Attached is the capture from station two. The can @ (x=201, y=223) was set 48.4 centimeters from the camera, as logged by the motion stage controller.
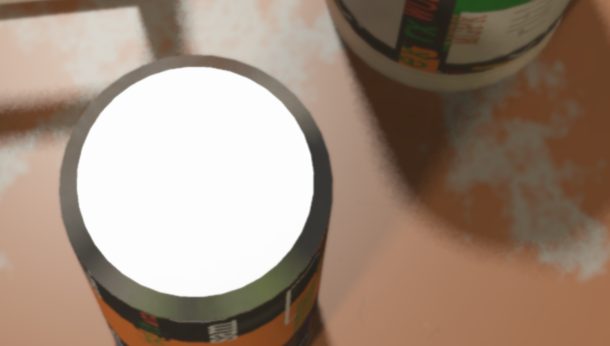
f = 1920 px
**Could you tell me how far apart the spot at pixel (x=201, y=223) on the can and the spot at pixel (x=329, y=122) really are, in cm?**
19.8 centimeters

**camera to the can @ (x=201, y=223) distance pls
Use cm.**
48.4 centimeters

